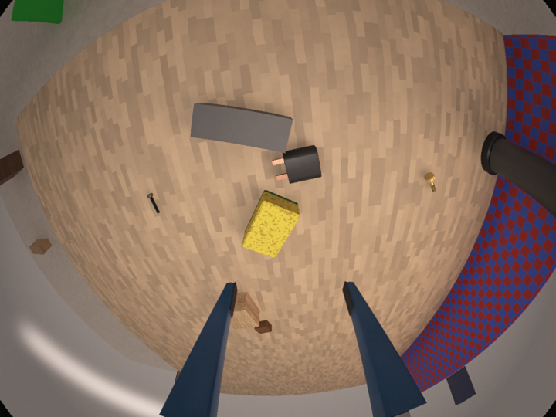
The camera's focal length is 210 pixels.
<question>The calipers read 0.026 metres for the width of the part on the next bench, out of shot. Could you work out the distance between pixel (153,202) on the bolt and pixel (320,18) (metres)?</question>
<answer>0.367 metres</answer>
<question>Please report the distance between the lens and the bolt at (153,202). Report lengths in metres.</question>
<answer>0.303 metres</answer>
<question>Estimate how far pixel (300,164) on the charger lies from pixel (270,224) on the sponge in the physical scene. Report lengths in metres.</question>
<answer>0.09 metres</answer>
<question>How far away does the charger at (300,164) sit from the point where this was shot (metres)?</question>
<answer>0.259 metres</answer>
